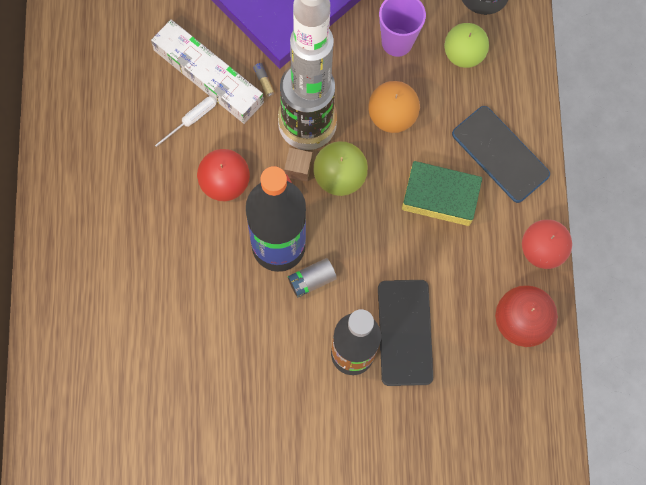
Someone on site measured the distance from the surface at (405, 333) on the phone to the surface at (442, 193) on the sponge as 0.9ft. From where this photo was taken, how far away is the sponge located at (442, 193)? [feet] 7ft.
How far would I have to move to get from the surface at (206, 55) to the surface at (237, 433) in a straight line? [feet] 2.4ft.
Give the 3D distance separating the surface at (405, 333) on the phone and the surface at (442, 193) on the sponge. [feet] 0.9ft.
